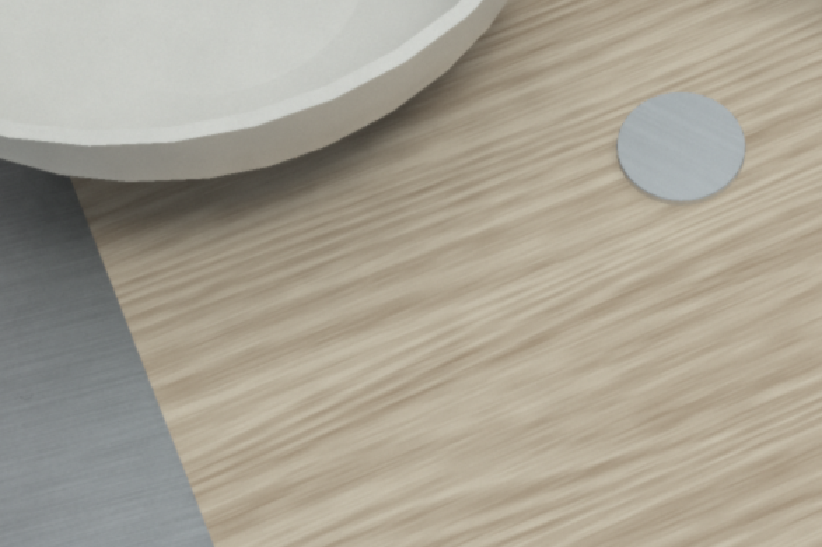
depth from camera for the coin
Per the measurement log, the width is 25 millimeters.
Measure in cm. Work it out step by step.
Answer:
Real span = 2.5 cm (as stated)
Edges: (616, 148), (744, 148)
Span in the image = 744 - 616 = 128 px
Focal length ~ 2120 px
Distance from the camera = focal length * real span / span in the image = 2120 * 2.5 / 128 = 41.4 cm
